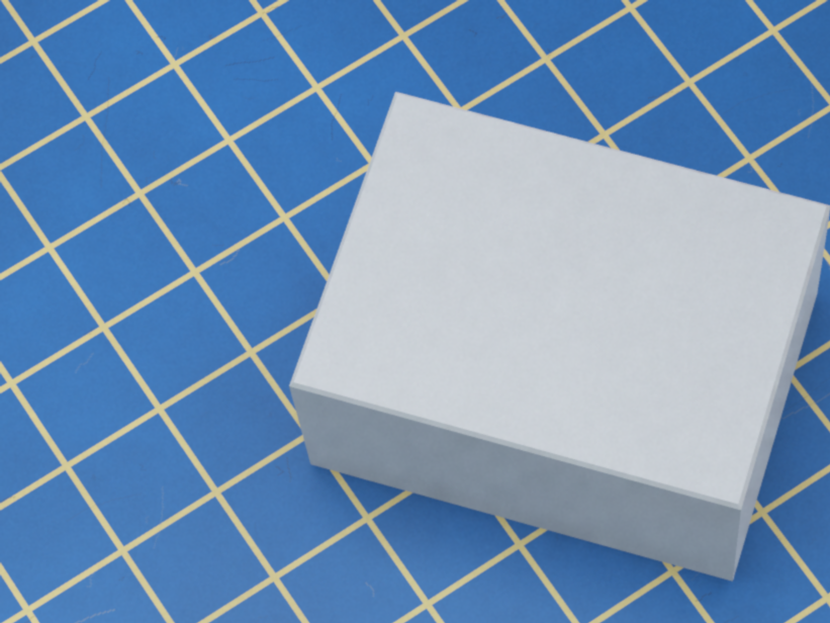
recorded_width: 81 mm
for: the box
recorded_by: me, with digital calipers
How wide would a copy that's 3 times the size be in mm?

243 mm

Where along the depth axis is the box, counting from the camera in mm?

488 mm

